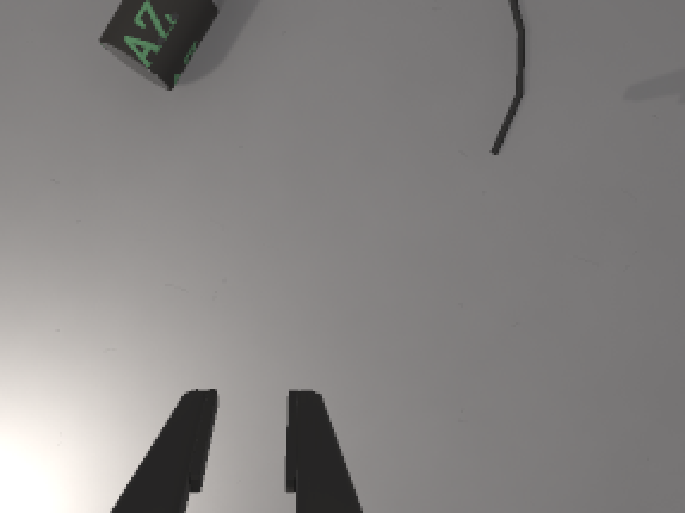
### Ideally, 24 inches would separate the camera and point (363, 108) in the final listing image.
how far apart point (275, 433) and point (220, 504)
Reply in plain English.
Straight line: 1.6 inches.

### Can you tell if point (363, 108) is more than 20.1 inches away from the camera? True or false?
false

